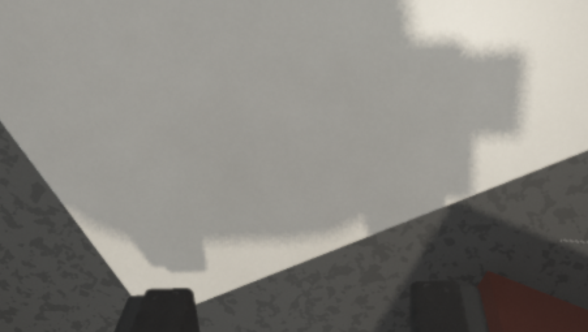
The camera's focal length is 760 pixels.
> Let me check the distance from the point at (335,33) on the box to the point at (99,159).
Approximately 1.9 inches.
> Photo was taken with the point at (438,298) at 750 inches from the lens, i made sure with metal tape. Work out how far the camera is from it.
Roughly 4.6 inches. The 750 inches figure must have the wrong number or unit.
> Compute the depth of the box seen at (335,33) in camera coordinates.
Approximately 5 inches.
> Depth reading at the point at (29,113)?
Approximately 5.4 inches.
